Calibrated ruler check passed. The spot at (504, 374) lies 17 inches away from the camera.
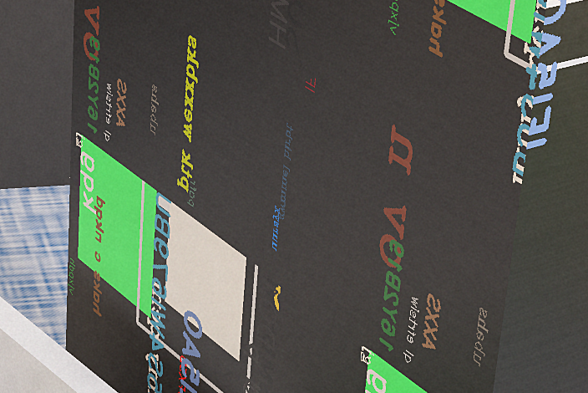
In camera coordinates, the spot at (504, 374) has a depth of 17 inches.
